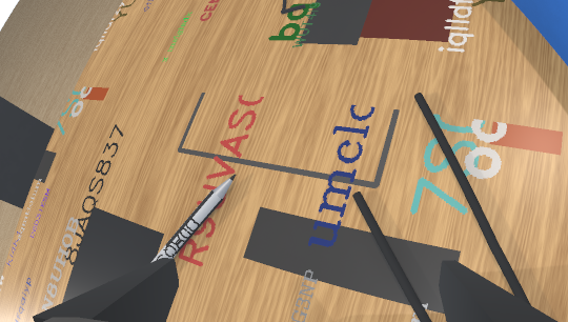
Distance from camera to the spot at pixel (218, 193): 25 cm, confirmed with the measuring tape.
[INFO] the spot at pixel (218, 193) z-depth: 25 cm
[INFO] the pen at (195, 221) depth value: 25 cm
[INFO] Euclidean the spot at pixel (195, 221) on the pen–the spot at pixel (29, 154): 175 cm
